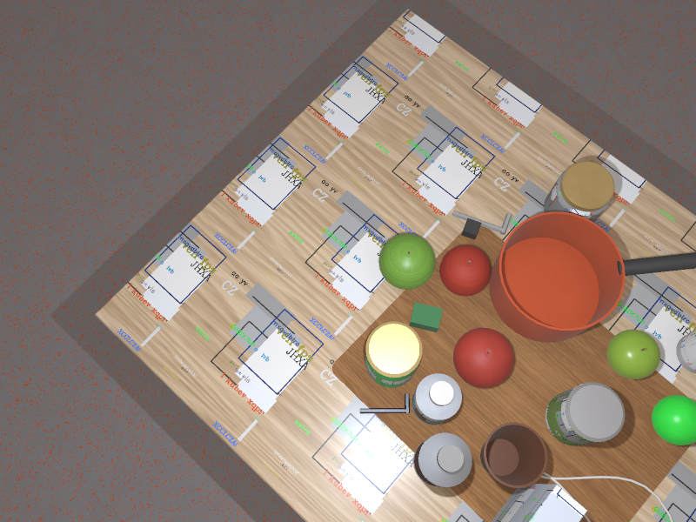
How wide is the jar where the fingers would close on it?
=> ~3.2 in
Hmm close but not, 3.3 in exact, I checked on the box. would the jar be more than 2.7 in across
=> Yes
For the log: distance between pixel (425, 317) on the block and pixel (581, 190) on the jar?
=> ~11.6 in
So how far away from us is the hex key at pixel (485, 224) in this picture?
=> ~43 in
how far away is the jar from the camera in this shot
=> ~39.5 in
